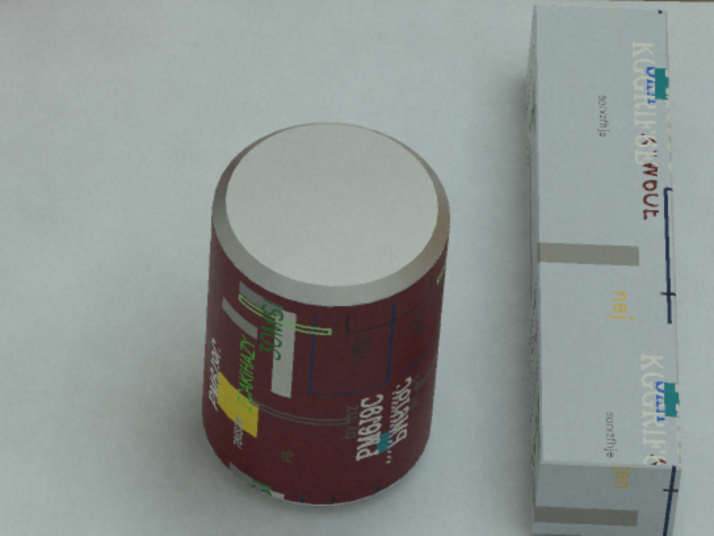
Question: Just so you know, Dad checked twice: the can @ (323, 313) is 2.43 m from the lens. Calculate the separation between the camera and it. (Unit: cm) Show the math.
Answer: Distance = 243.0 cm (as stated)
Answer: 243.0 cm
